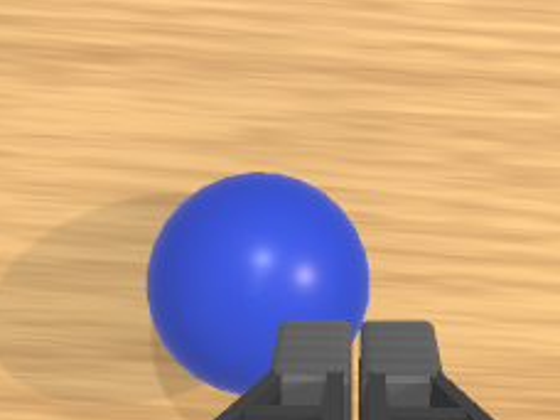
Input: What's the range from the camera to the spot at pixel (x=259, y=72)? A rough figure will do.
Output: 18 centimetres
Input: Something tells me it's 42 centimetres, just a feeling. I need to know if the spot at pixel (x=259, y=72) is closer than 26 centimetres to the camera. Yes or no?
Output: yes
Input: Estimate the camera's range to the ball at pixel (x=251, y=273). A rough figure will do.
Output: 14 centimetres
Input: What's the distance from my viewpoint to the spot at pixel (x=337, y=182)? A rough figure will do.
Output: 18 centimetres
